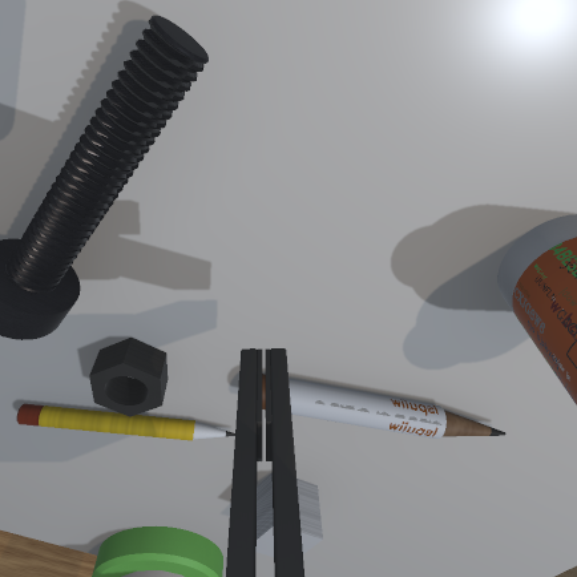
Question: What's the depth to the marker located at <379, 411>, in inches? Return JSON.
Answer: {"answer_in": 9.5}

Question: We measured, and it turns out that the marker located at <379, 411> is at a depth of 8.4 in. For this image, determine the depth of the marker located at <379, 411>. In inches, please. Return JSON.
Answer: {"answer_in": 8.4}

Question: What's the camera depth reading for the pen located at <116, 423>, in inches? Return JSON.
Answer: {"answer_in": 8.6}

